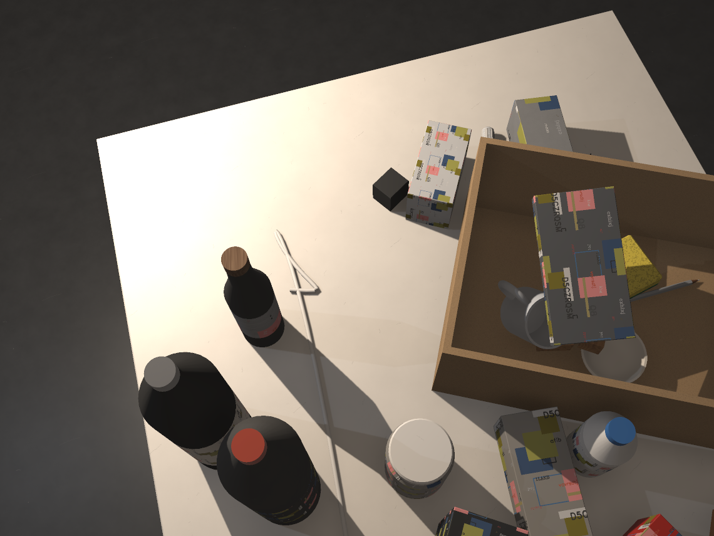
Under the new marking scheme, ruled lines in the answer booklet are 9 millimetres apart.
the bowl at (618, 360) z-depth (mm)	979
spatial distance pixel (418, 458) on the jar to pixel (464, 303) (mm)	277
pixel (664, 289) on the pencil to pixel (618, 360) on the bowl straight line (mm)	128
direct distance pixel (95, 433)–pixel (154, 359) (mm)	1108
